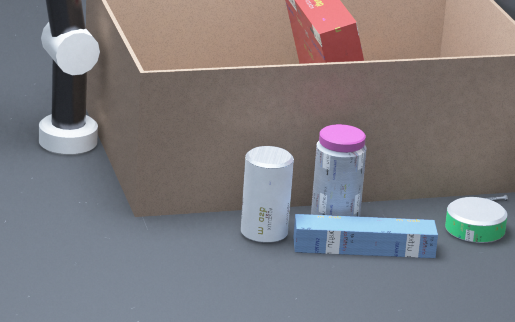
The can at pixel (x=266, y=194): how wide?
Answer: 0.07 m
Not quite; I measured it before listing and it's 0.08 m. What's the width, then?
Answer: 0.08 m
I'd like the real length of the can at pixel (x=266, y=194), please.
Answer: 0.16 m
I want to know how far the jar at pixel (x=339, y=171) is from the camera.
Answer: 3.27 m
